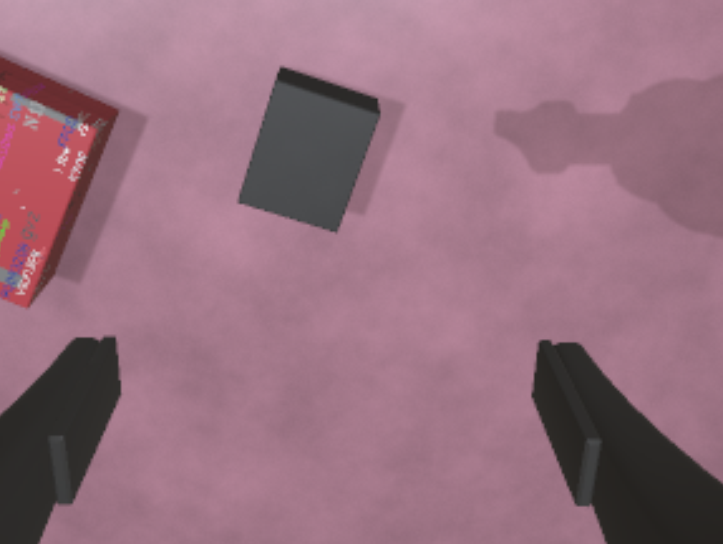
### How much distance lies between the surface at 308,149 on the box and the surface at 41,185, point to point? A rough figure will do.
13 centimetres.

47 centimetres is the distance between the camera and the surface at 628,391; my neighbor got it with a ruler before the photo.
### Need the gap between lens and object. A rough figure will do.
47 centimetres.

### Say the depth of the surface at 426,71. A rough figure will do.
37 centimetres.

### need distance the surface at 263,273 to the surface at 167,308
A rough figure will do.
6 centimetres.

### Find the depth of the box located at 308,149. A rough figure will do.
36 centimetres.

